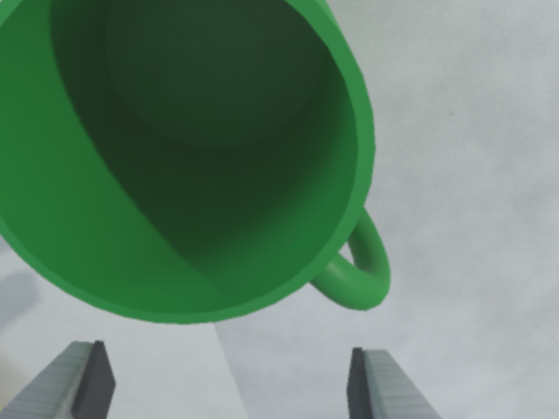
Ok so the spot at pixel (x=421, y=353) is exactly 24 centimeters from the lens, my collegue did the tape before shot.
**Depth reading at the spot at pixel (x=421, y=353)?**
24 centimeters

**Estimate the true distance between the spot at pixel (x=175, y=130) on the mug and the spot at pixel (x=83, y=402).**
Approximately 11 centimeters

